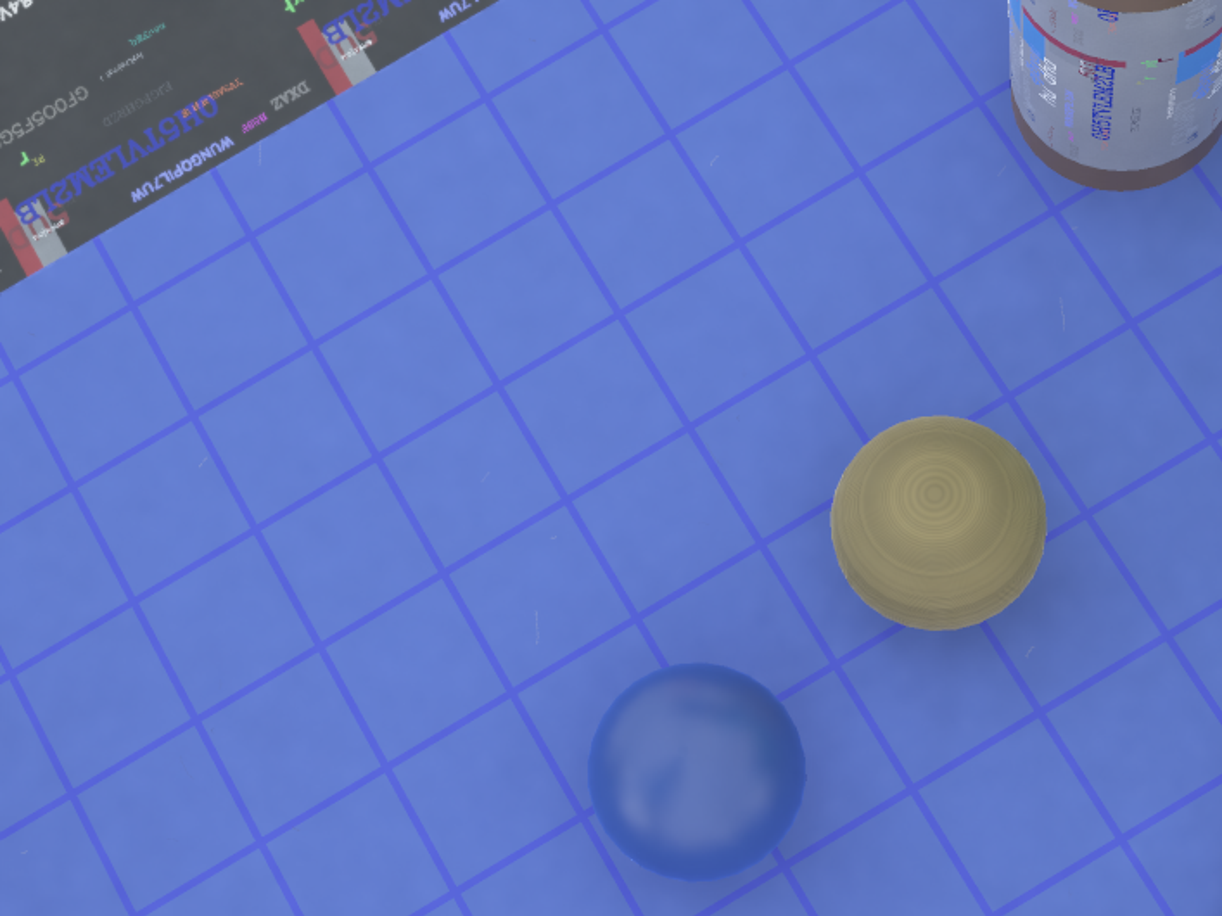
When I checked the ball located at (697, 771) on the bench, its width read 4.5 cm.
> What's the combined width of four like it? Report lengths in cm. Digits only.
18
